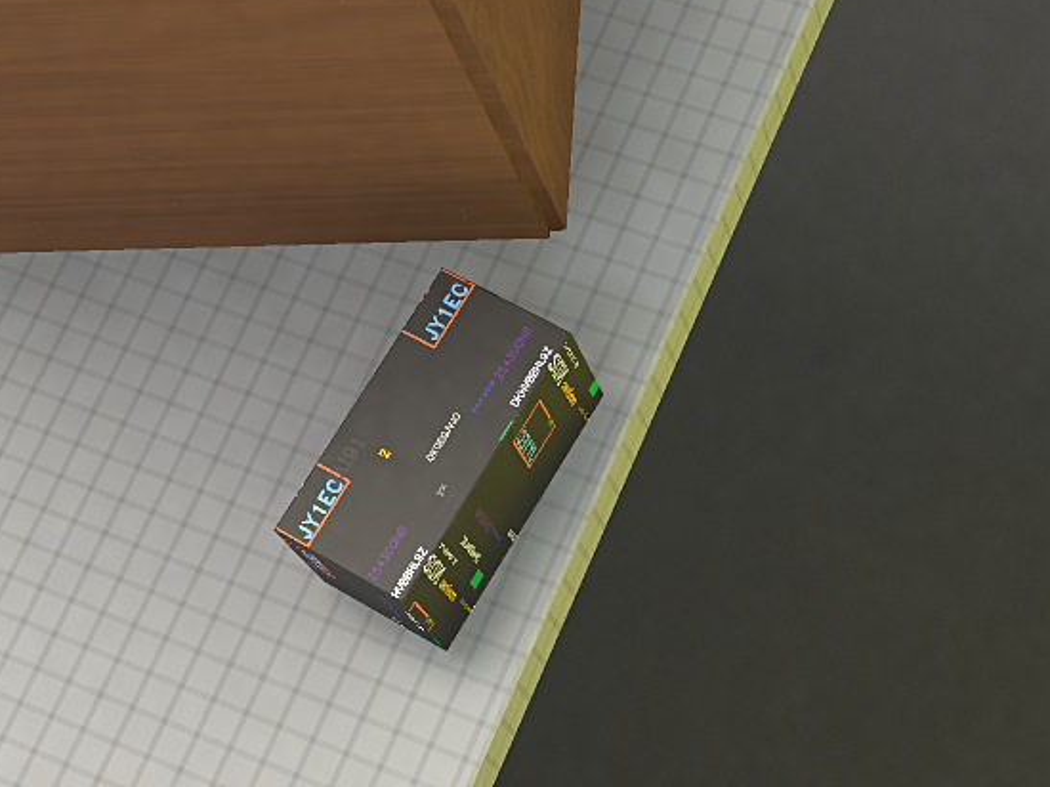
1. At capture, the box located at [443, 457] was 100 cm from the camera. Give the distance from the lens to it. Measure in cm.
100 cm
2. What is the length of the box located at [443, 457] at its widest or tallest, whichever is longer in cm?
13 cm
